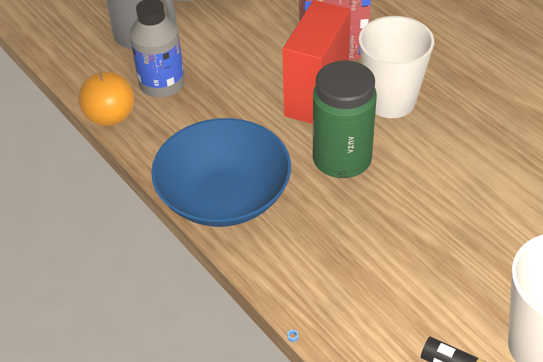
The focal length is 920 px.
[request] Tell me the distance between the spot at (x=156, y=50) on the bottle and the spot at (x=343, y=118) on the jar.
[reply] 0.238m
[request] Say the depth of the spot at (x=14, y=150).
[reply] 2.083m
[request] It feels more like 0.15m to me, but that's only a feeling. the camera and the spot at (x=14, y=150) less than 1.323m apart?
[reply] no
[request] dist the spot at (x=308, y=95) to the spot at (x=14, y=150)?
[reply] 1.266m
